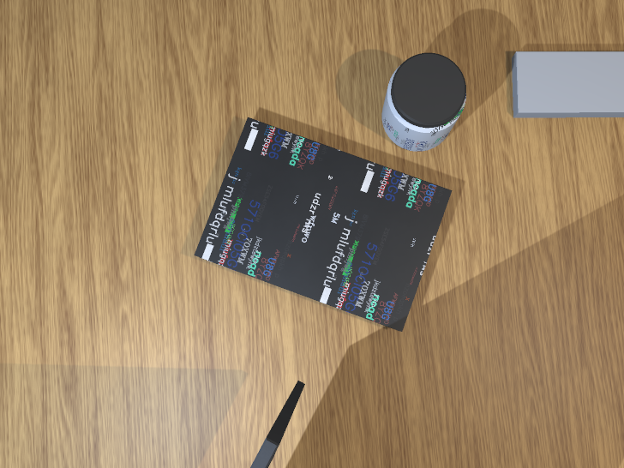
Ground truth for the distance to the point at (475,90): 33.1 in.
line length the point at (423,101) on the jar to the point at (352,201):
5.6 in
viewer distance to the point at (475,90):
33.1 in
